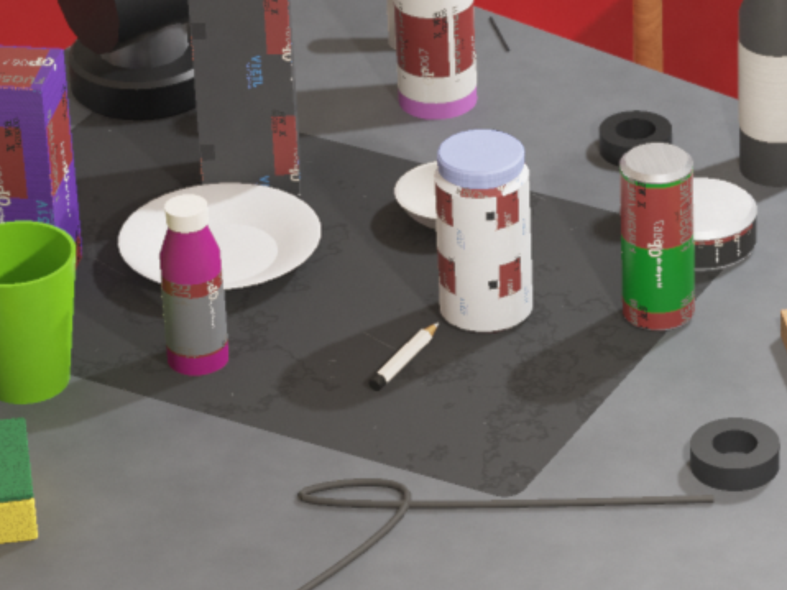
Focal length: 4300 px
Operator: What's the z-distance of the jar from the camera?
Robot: Approx. 3.09 m.
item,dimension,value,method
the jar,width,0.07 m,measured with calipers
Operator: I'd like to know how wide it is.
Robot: 0.07 m.
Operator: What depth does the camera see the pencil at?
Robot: Approx. 3.27 m.
